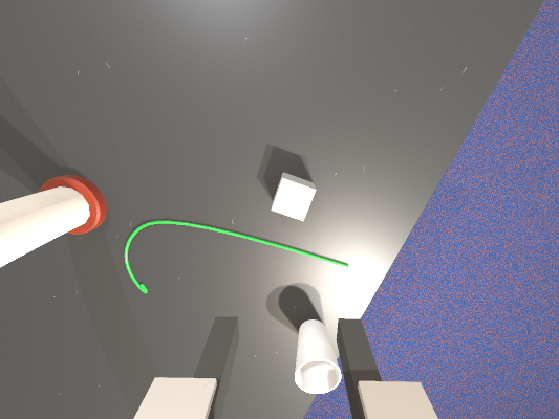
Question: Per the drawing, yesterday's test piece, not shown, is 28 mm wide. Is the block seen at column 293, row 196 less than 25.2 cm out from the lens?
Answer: nope

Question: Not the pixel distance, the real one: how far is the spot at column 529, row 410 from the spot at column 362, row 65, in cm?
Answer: 236.8 cm

